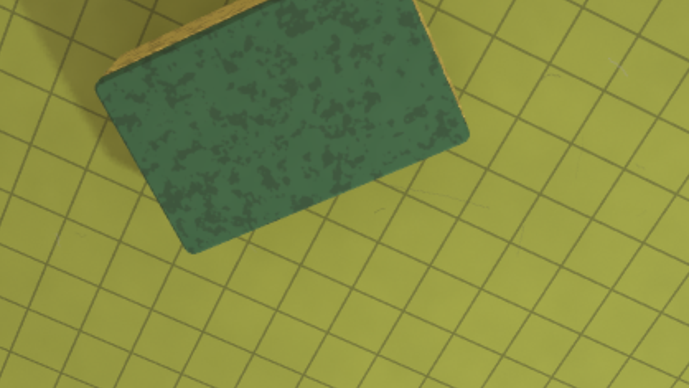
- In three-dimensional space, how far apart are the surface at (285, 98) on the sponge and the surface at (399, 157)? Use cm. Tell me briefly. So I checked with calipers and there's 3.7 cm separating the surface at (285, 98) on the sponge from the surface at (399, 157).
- 3.7 cm
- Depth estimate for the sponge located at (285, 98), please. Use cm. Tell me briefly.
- Depth: 26.9 cm.
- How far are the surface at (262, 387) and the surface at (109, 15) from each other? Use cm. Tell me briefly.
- Straight line: 14.2 cm.
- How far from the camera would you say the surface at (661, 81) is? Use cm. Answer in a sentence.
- The camera is 29.8 cm from the surface at (661, 81).
